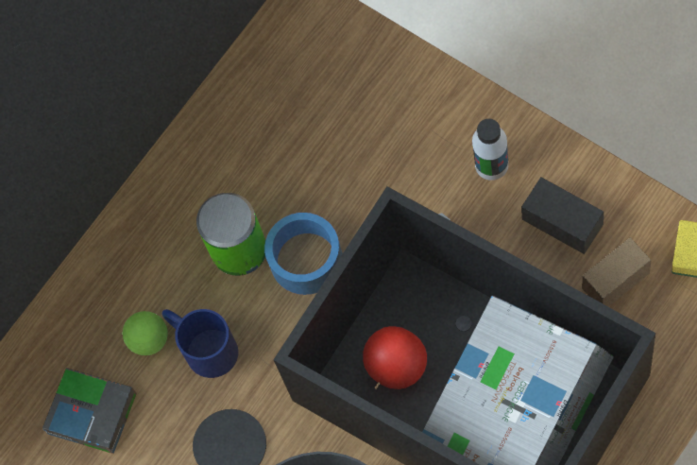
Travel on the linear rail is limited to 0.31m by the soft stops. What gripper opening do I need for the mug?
0.07m.
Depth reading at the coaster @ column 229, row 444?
2.48m.
